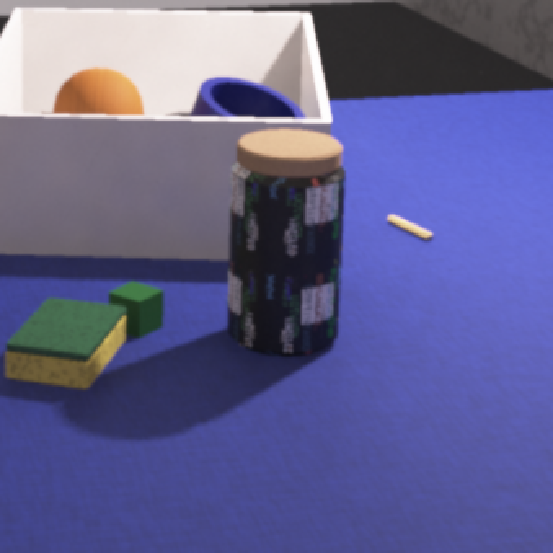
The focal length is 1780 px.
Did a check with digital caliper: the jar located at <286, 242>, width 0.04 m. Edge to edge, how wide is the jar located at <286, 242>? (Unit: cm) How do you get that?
Actual size ≈ 4.0 cm (given)
So the width is 4.0 cm.
